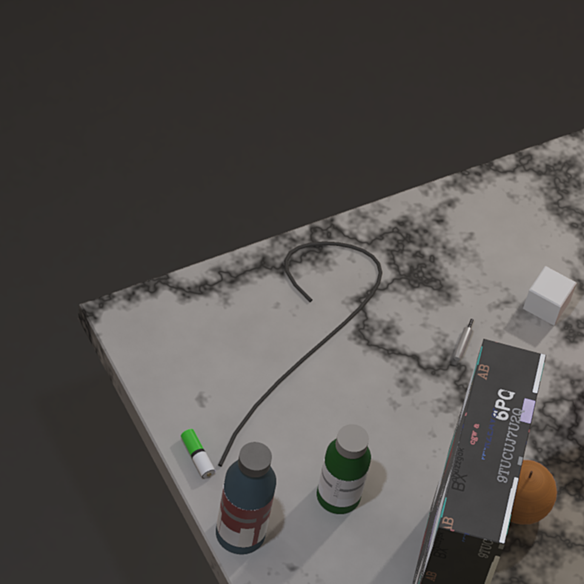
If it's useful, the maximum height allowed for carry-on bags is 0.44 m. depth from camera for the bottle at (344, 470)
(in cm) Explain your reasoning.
Physical size ≈ 4.2 cm
Endpoints: (323, 463), (366, 474)
Apparent size = √((366 - 323)² + (474 - 463)²) = 44 px
Focal length ≈ 2720 px
Depth = focal length × physical size / apparent size = 2720 × 4.2 / 44 = 259.6 cm
